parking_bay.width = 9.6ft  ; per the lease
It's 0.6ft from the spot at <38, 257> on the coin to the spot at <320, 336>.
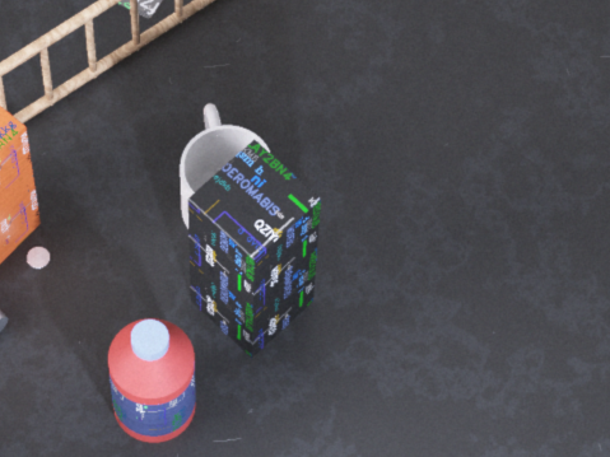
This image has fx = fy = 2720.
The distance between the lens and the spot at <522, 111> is 5.7ft.
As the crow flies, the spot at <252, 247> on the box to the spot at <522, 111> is 0.9ft.
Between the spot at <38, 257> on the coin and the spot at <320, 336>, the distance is 0.6ft.
